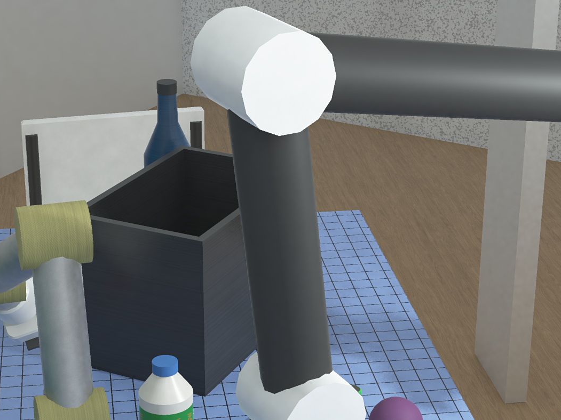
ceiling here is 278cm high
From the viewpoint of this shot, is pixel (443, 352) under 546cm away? Yes
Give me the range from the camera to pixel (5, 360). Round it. Roughly 188cm
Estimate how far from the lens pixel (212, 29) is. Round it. Roughly 128cm
